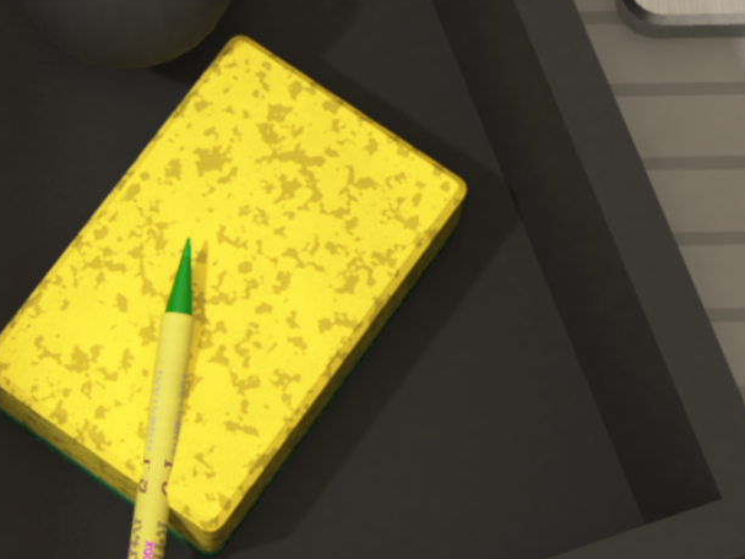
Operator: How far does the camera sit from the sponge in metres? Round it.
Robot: 0.66 m.
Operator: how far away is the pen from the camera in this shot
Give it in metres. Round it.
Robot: It's roughly 0.65 m from the lens.
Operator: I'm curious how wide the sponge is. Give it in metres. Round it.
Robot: Close to 0.07 m.
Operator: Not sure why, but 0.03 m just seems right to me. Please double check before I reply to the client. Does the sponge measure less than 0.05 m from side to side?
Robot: no
